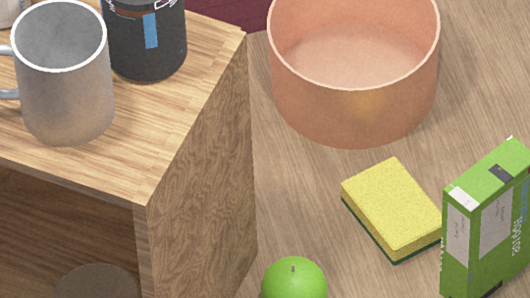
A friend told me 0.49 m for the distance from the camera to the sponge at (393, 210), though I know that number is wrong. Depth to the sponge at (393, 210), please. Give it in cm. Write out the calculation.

Actual size ≈ 7.0 cm
Edges: (366, 232), (421, 188)
Size in pixels = sqrt((421 - 366)^2 + (232 - 188)^2) = 70 px
Focal length ≈ 2880 px
Depth = focal length * actual size / size in pixels = 2880 * 7.0 / 70 = 288.0 cm
